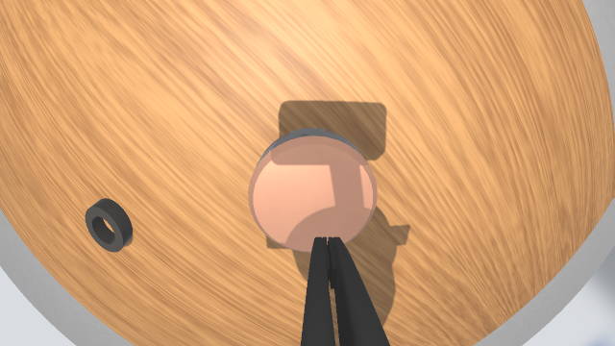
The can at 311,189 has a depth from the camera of 15.4 centimetres.
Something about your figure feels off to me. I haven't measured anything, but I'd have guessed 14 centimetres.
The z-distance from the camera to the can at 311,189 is 15.4 centimetres.
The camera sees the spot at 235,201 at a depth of 19.5 centimetres.
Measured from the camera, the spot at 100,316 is 27.2 centimetres away.
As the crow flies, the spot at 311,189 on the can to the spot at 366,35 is 11.2 centimetres.
